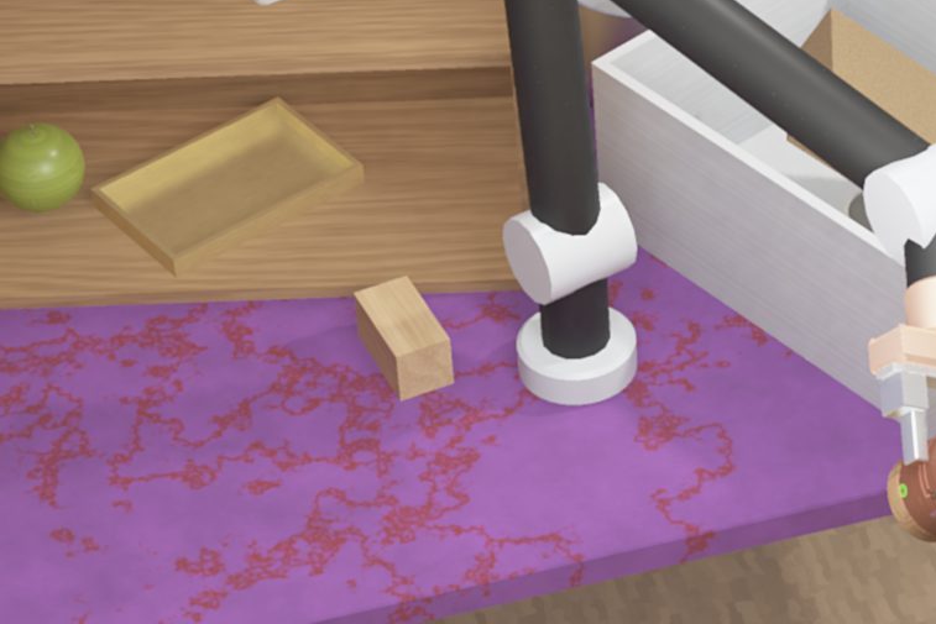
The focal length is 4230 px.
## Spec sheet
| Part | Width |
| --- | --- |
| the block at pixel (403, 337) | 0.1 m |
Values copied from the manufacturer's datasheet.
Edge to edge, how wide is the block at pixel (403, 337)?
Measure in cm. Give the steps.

Real size ~ 10.0 cm, as given
There's nothing to calculate: the width is 10.0 cm.
